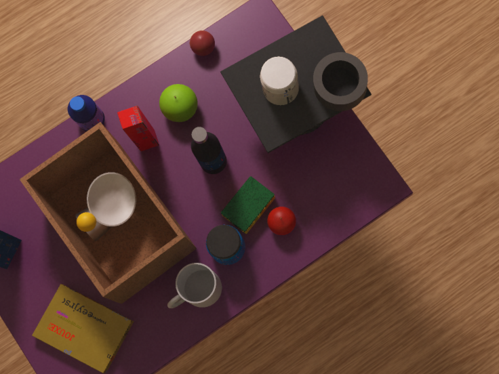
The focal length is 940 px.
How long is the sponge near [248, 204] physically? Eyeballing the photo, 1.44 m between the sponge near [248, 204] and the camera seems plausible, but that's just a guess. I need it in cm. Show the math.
Distance ≈ 203.5 cm
Edge pixels: (232, 224), (263, 186)
Size in the image = √((263 - 232)² + (224 - 186)²) = 49 px
Physical size = distance · size in the image / focal length = 203.5 · 49 / 940 = 10.6 cm
